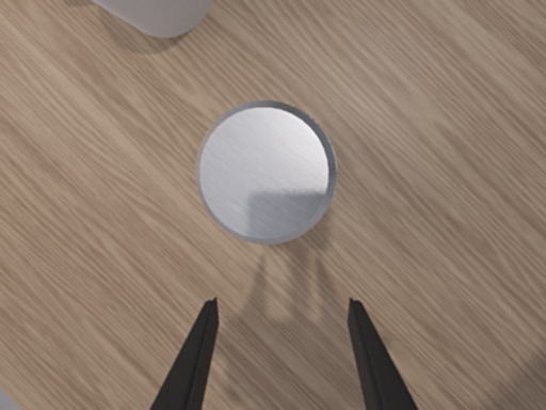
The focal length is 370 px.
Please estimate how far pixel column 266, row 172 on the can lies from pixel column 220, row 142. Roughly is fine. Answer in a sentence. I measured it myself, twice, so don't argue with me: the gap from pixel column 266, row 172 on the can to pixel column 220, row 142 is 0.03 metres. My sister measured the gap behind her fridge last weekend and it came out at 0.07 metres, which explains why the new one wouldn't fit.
I get 0.03 metres.
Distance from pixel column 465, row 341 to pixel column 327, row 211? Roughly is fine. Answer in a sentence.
I get 0.16 metres.
